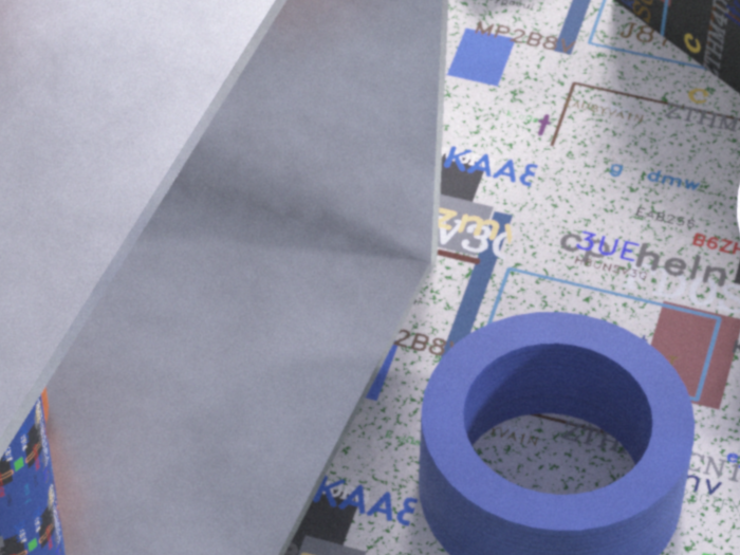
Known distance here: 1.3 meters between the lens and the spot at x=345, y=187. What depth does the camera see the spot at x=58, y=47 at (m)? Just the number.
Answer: 0.914
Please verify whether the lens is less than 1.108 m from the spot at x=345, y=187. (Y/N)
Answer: N
